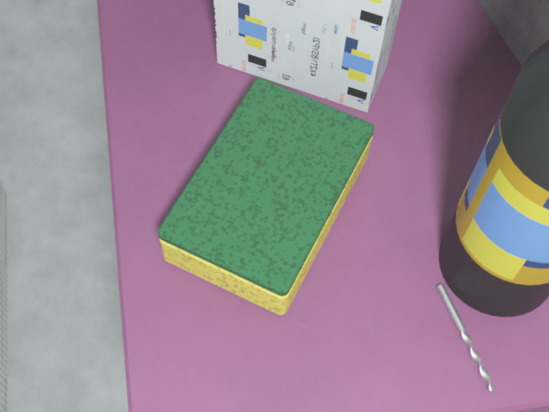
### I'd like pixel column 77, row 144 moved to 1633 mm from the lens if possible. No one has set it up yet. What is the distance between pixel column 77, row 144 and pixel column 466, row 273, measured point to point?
949 mm.

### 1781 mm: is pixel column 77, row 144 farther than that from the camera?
No.

